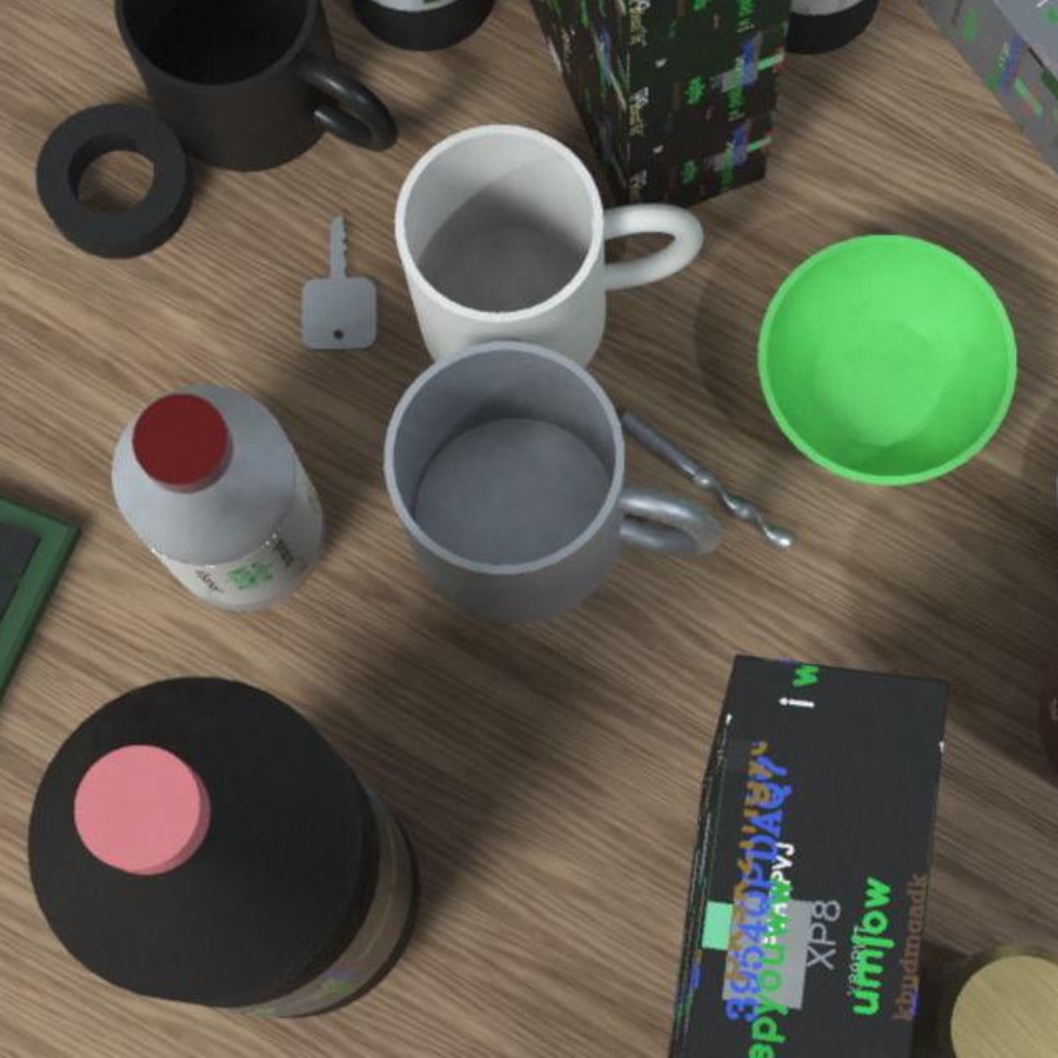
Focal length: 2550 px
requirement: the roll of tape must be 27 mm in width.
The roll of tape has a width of 55 mm.
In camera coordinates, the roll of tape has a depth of 969 mm.
